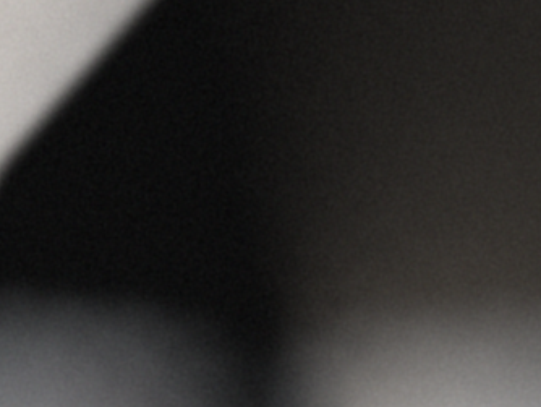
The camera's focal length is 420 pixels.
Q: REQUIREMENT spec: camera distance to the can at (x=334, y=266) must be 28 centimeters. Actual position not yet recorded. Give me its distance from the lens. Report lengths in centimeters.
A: 0.5
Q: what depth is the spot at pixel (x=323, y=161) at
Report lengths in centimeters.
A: 0.5
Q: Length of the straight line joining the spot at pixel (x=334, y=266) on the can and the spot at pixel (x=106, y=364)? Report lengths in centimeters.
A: 0.3
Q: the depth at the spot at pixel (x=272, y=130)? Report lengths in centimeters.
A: 0.5
